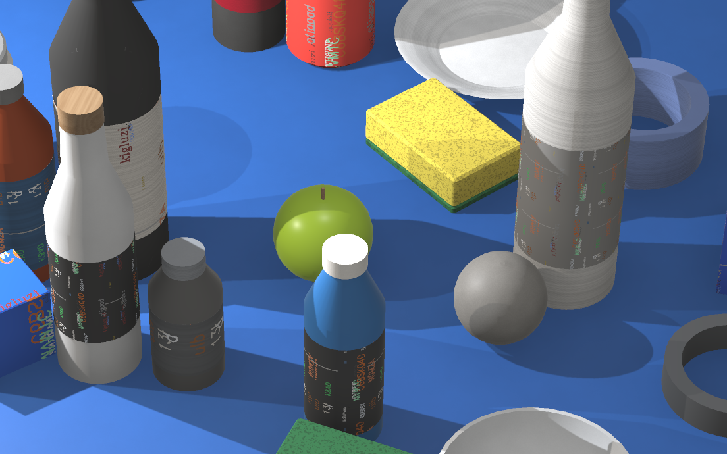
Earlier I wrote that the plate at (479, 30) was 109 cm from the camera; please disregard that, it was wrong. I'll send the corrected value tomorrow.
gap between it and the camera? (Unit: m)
2.09 metres

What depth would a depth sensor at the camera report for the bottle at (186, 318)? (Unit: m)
1.73 metres

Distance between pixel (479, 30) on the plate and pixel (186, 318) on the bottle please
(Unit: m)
0.47 metres

